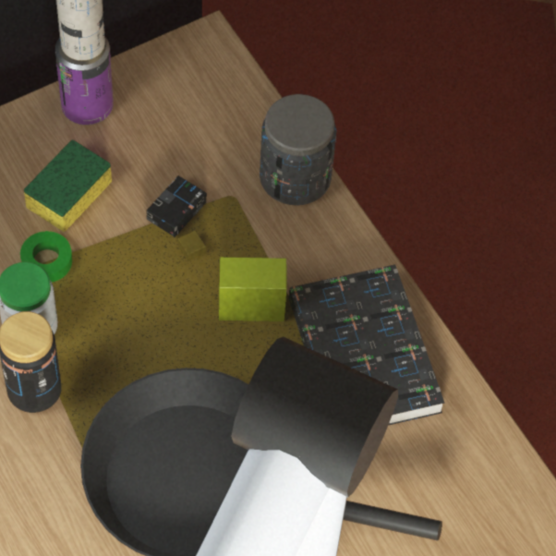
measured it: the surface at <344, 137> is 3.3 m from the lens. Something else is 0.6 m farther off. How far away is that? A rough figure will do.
That would be 3.9 m.
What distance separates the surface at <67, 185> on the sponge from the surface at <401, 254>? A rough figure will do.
It comes to 1 m.
